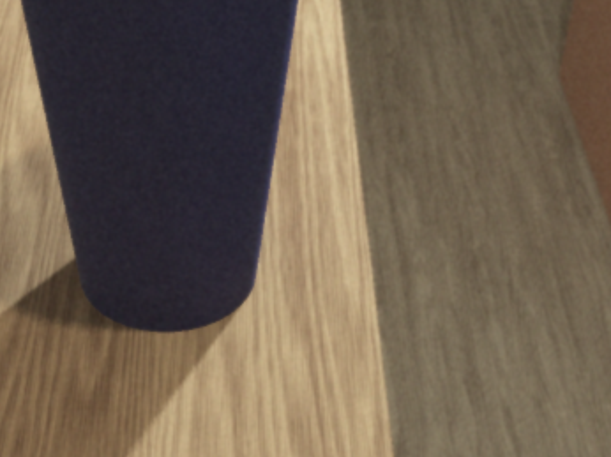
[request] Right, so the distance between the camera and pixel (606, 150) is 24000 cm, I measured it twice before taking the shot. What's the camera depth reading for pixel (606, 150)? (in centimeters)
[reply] 24000 cm can't be right. It looks like about 188.2 cm.
